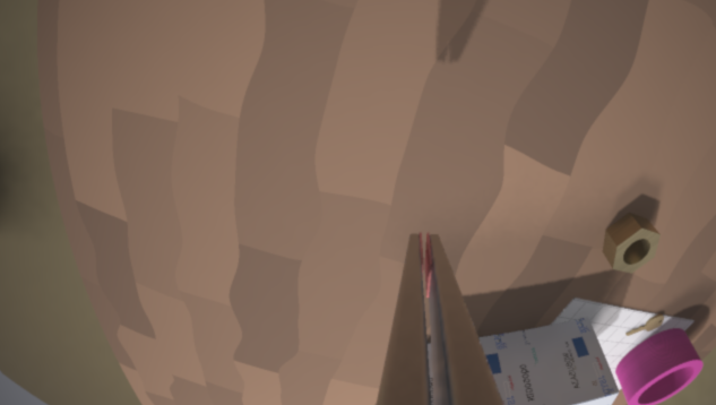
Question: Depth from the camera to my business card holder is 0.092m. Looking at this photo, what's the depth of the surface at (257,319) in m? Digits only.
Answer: 0.311

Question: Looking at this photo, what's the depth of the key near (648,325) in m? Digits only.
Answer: 0.28

